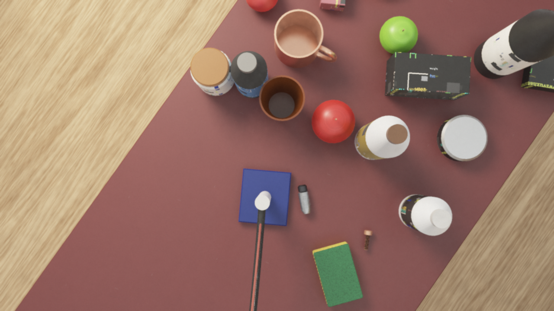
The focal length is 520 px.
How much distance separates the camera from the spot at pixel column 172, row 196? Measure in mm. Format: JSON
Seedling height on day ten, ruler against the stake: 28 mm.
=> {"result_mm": 985}
